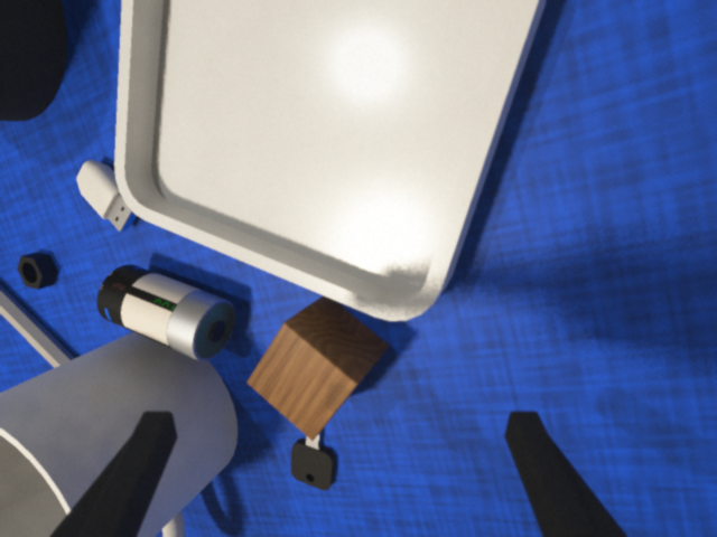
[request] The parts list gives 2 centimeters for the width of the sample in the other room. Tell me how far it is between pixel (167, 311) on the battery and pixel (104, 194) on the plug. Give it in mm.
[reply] Approx. 60 mm.
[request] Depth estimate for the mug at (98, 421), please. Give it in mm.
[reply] Approx. 163 mm.
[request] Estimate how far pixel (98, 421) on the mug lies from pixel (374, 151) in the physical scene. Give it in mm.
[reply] Approx. 133 mm.
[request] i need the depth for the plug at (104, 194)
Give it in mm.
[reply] Approx. 196 mm.
